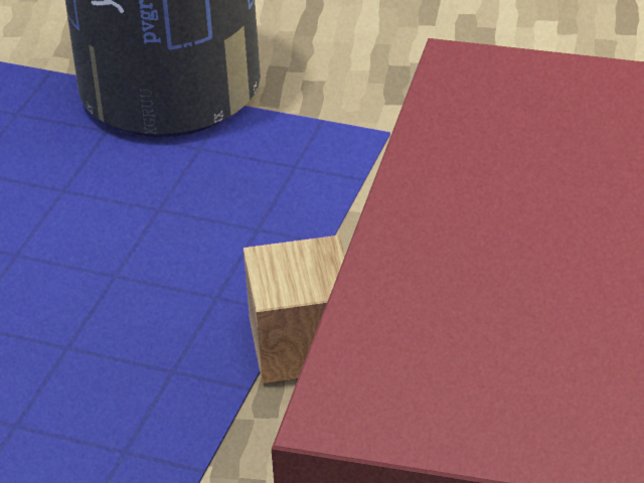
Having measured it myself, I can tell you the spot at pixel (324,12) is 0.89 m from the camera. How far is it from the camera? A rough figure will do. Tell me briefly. From what you told me, 0.89 m.
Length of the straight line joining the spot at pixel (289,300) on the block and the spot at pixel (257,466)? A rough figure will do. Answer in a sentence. I get 0.06 m.
